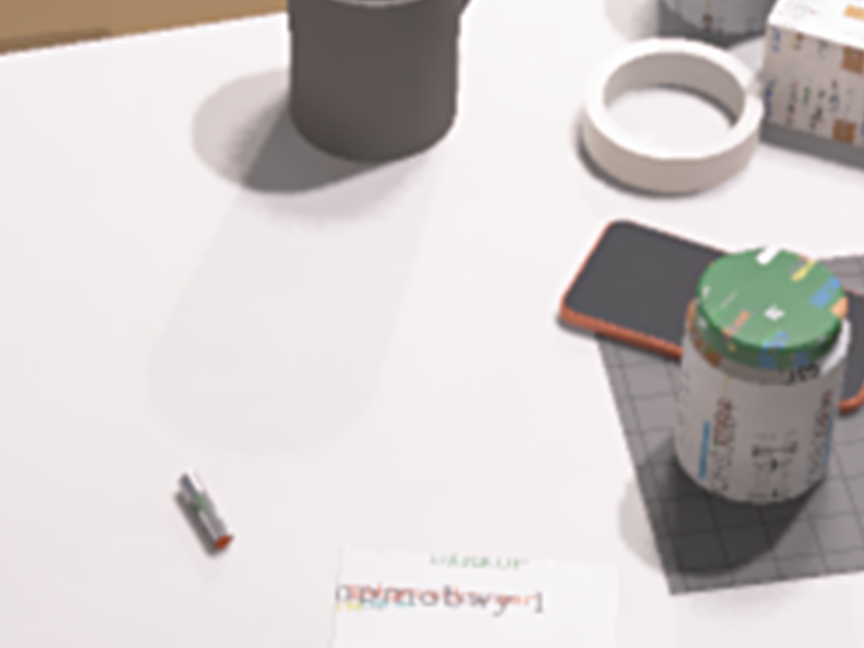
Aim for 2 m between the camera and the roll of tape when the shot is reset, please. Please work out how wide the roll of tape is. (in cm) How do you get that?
Depth ≈ 185.9 cm
Edges: (585, 115), (760, 115)
Size in pixels = 760 − 585 = 175 px
Focal length ≈ 3580 px
Physical size = depth × size in pixels / focal length = 185.9 × 175 / 3580 = 9.1 cm
